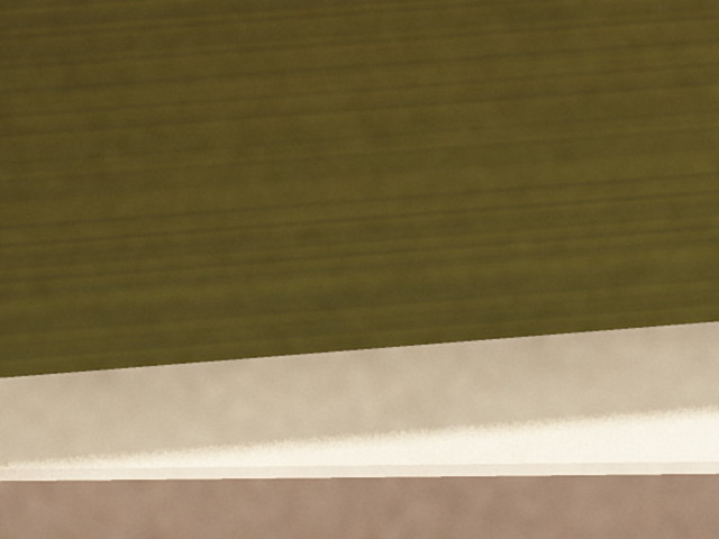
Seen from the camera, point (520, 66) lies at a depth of 380 mm.
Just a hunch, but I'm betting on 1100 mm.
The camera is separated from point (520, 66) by 380 mm.
